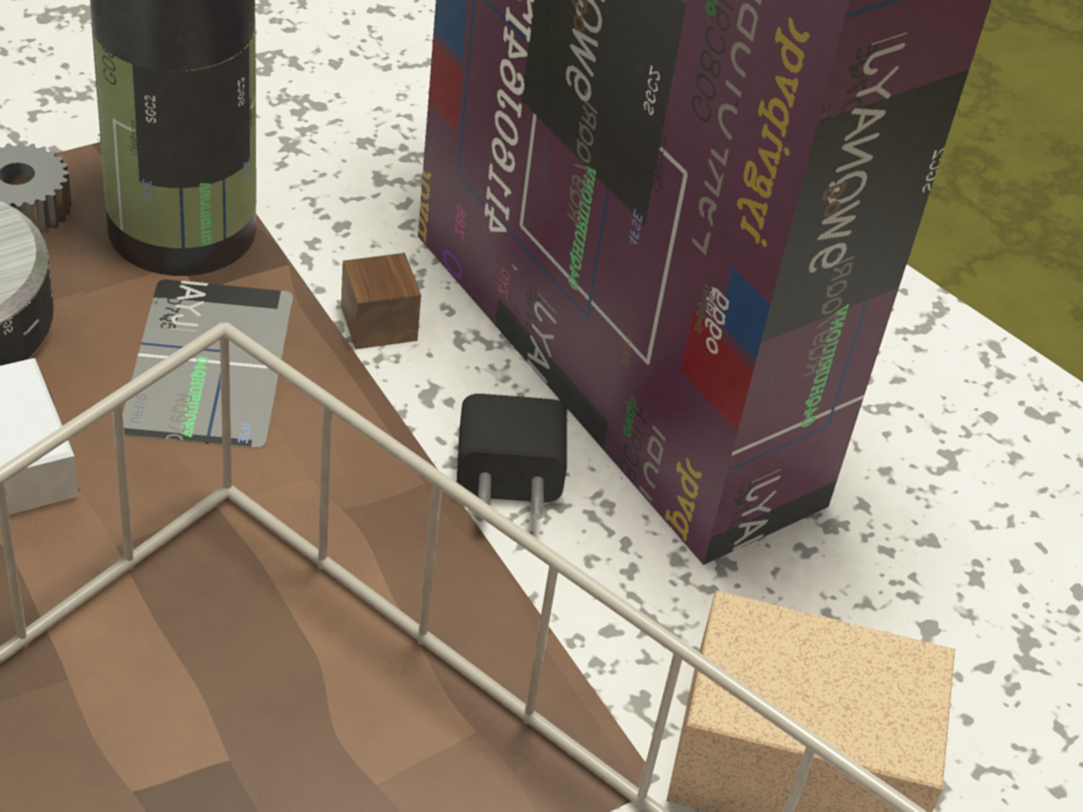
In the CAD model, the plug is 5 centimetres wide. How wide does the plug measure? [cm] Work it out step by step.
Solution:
Physical size = 5.0 cm (as stated)
So the width is 5.0 cm.
